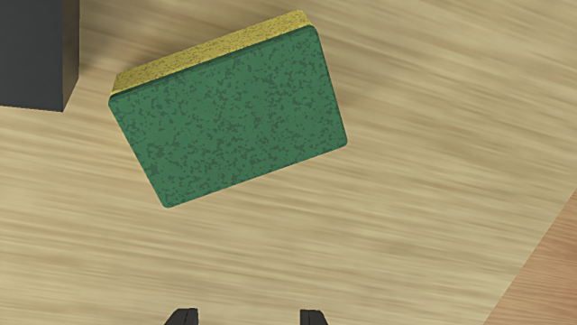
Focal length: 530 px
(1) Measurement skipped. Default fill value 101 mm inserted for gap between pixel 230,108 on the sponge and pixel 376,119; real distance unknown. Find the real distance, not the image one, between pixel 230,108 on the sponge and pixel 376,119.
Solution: 84 mm
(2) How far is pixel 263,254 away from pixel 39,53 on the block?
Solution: 161 mm
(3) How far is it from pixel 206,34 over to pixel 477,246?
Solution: 206 mm
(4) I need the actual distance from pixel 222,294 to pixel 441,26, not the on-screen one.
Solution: 187 mm
